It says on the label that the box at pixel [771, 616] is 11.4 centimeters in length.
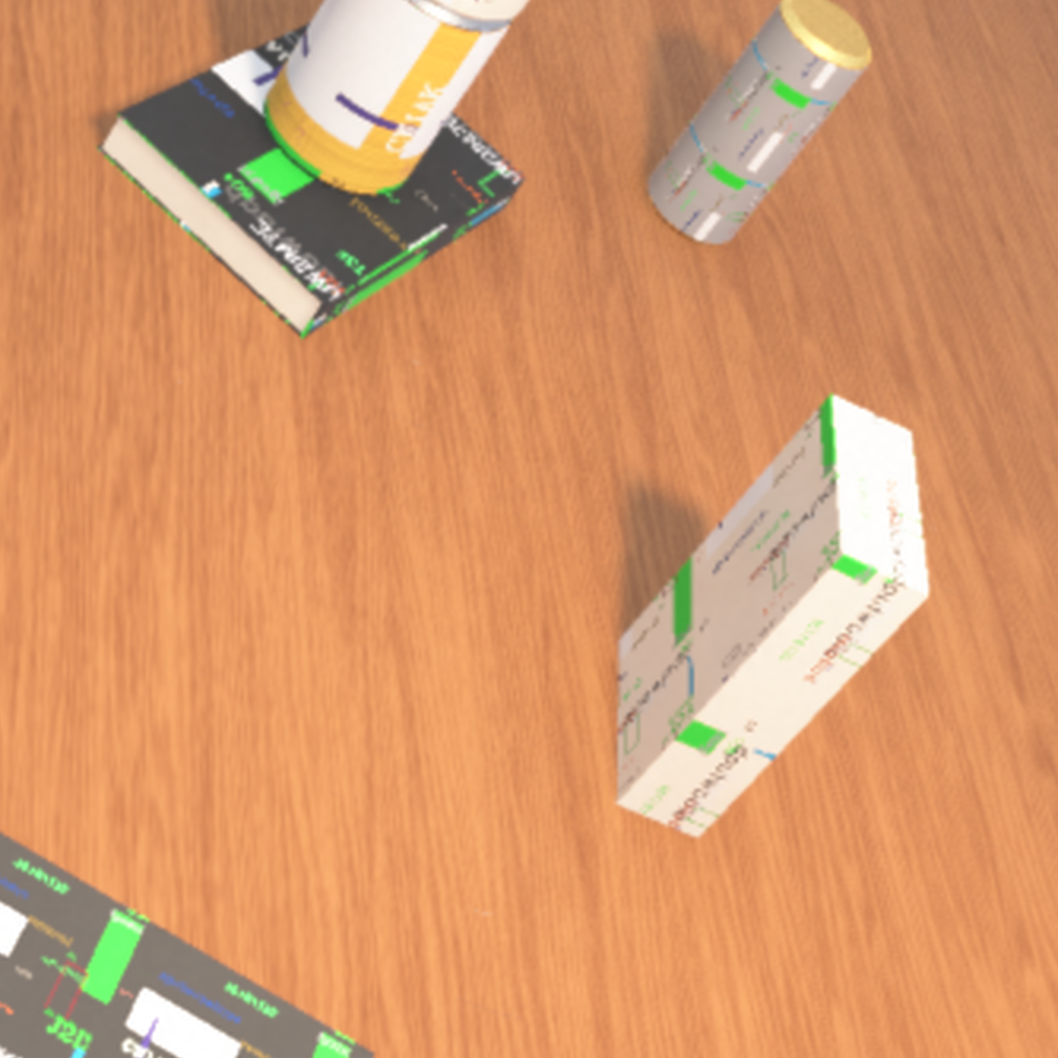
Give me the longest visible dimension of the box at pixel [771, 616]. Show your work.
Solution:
Actual size = 11.4 cm (from the question)
Answer: 11.4 cm
